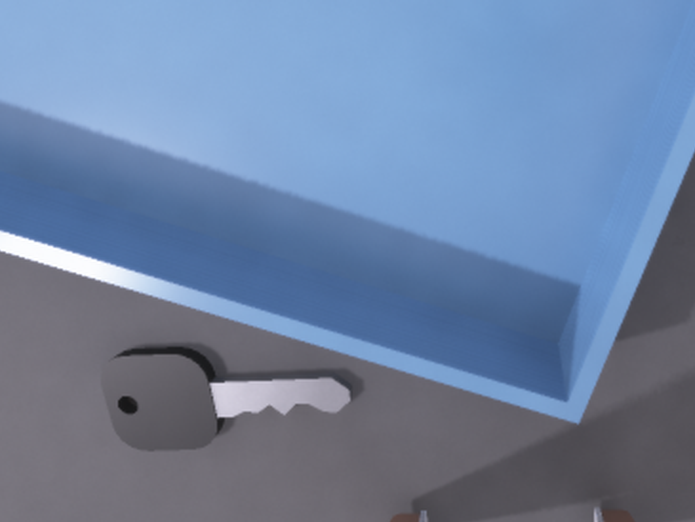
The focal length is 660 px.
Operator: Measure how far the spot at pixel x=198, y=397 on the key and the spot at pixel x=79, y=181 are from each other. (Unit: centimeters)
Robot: Approximately 4.4 cm.
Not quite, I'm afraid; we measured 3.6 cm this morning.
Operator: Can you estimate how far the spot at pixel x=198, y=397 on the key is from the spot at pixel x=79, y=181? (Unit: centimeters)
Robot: Straight line: 3.6 cm.
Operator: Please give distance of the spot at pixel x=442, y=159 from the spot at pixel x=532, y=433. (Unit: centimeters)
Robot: Straight line: 4.7 cm.
